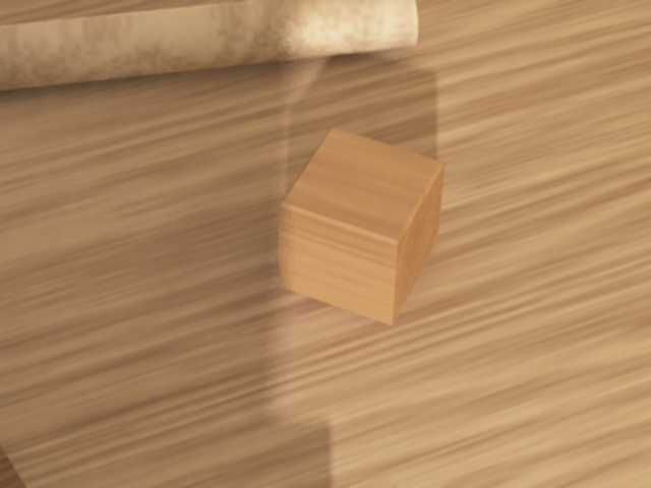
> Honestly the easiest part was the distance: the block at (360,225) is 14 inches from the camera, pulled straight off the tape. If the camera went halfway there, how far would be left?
7 inches
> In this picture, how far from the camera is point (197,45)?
16.9 inches
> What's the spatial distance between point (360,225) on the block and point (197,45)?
4 inches
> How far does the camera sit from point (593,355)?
14.5 inches
